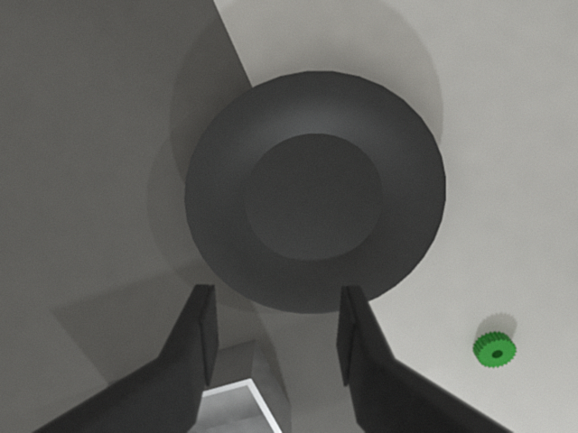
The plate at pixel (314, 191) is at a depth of 21.4 cm.
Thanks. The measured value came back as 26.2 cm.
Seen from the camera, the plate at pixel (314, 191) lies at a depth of 26.2 cm.
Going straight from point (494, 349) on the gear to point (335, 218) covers 19.3 cm.
